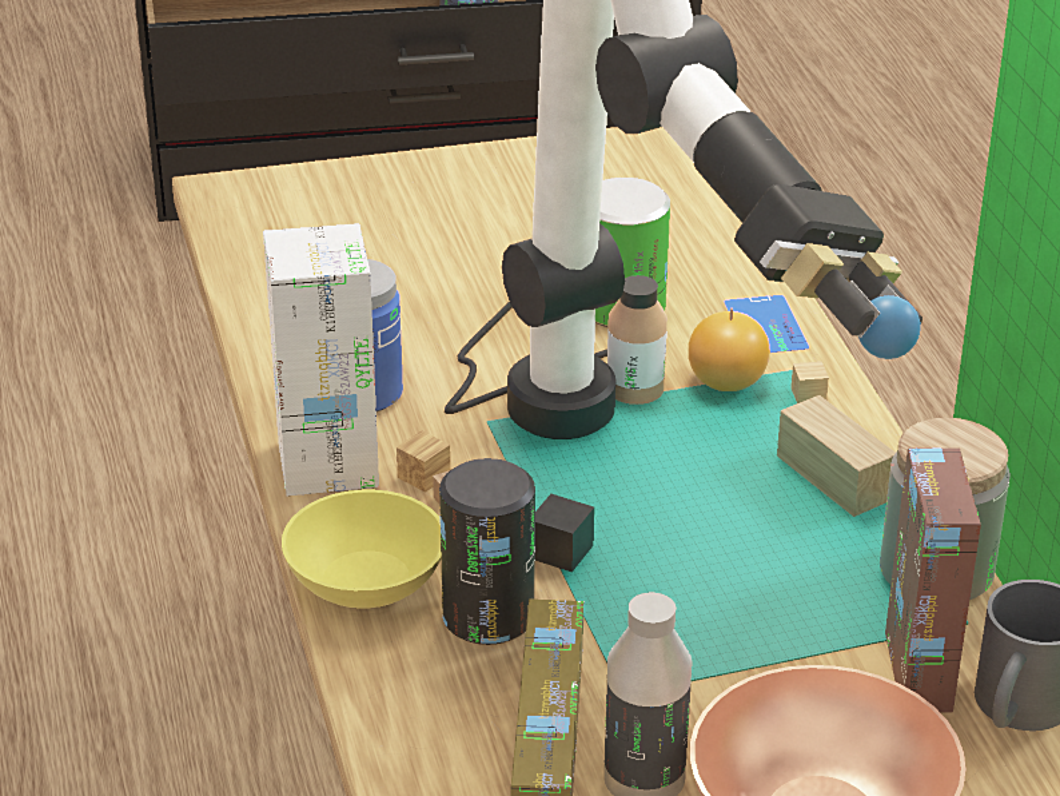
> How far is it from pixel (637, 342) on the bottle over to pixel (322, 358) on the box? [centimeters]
About 27 cm.
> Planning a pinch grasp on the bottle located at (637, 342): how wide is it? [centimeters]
Close to 5 cm.
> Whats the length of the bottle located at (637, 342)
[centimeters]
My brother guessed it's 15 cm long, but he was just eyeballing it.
Probably 11 cm.
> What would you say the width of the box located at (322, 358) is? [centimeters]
Around 7 cm across.
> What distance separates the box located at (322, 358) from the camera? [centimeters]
I'd say 177 cm.
